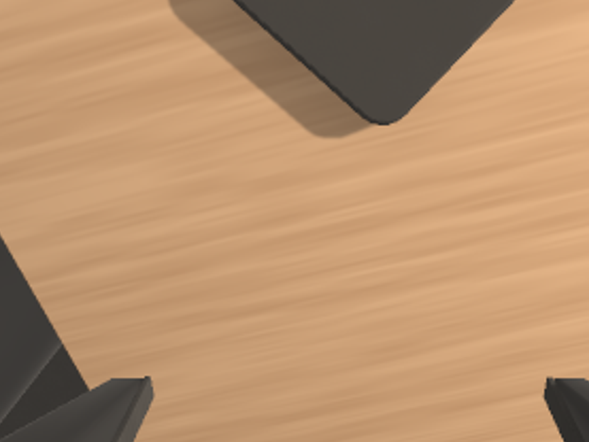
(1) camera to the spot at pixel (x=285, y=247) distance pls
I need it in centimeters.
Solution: 21.3 cm
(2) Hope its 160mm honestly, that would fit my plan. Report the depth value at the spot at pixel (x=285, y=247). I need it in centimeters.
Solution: 21.3 cm
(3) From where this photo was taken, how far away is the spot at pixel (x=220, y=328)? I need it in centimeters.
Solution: 23 cm
